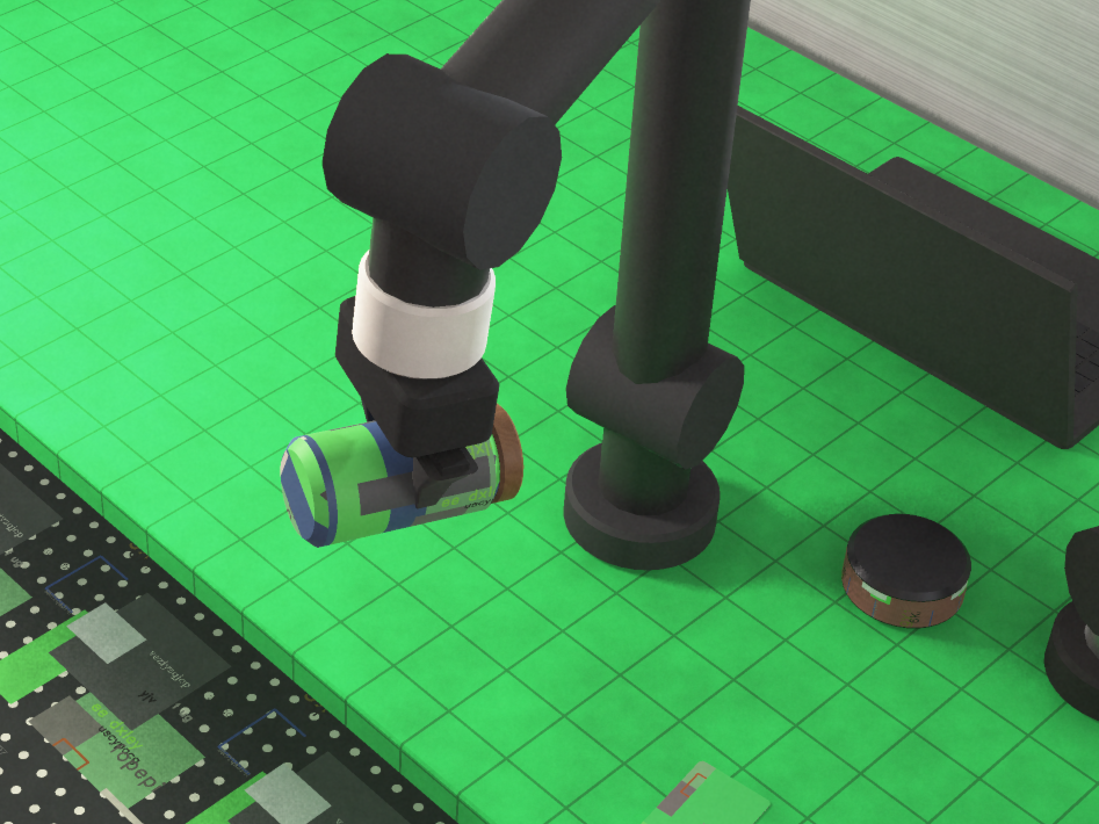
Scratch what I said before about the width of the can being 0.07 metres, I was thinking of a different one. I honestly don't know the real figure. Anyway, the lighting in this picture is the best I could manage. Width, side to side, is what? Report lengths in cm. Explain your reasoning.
Distance from the camera ≈ 151.6 cm
Opposite edges: (845, 555), (966, 586)
Size in pixels = √((966 − 845)² + (586 − 555)²) = 125 px
Focal length ≈ 2210 px
Real size = distance from the camera × size in pixels / focal length = 151.6 × 125 / 2210 = 8.6 cm
